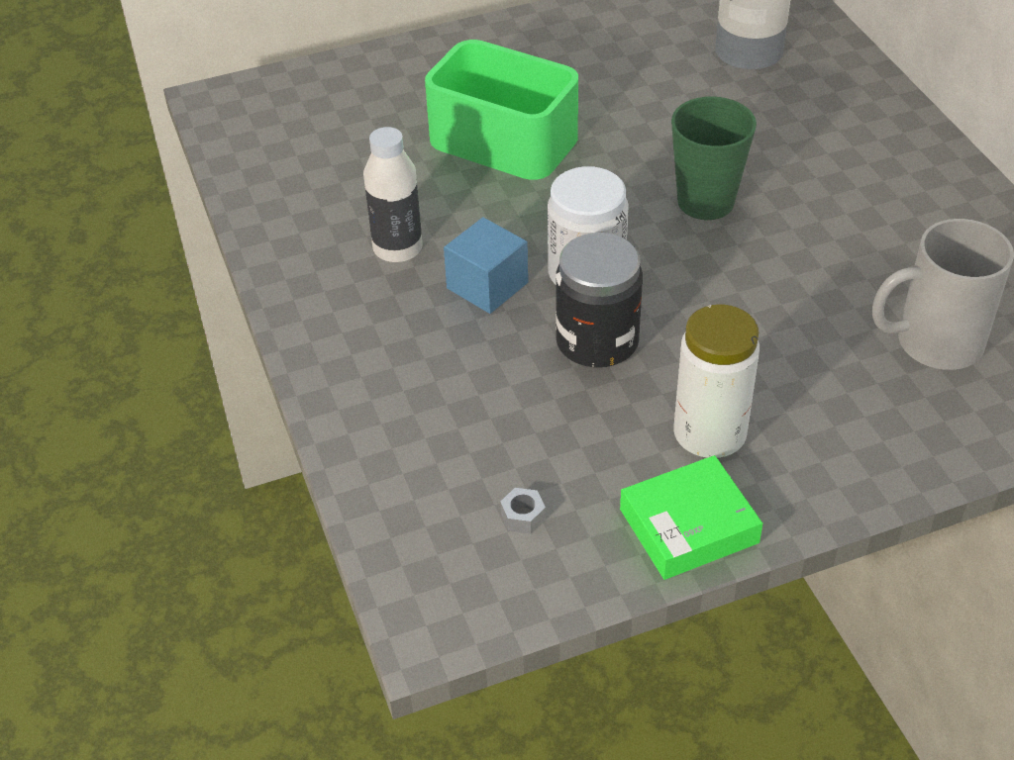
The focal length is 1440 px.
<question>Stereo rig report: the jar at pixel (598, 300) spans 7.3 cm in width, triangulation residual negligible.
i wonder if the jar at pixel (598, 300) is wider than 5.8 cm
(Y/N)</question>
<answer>Y</answer>
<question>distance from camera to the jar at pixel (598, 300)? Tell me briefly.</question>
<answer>Relative to the camera, the jar at pixel (598, 300) sits at a depth of 121.7 cm.</answer>
